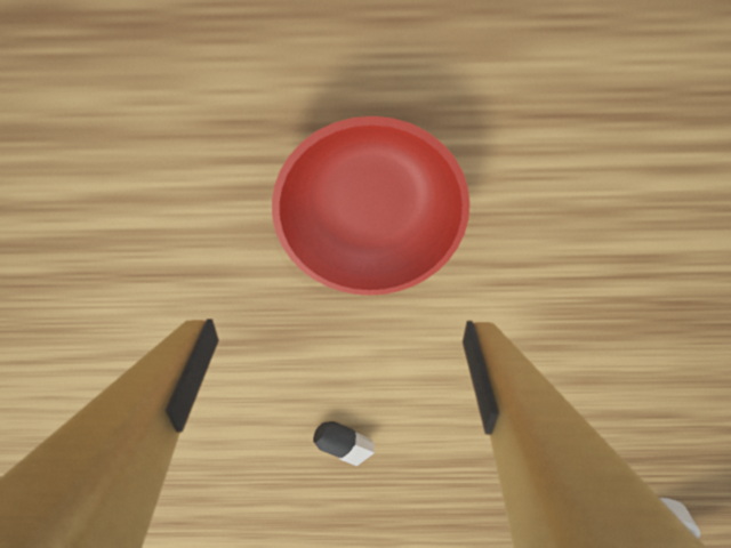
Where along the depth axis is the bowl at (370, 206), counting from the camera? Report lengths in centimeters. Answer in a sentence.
The distance between the lens and the bowl at (370, 206) is 18cm.
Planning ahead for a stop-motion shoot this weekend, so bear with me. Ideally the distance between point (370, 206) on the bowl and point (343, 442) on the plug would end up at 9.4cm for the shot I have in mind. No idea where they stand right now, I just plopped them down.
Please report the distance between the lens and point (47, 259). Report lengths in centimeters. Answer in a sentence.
Measured from the camera, point (47, 259) is 20.1cm away.
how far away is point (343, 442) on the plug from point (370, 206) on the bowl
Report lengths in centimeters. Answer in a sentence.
A string stretched from point (370, 206) on the bowl to point (343, 442) on the plug would measure 16.7cm.
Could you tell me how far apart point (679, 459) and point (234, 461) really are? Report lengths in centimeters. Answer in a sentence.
The vector from point (679, 459) to point (234, 461) has a length of 33.6cm.
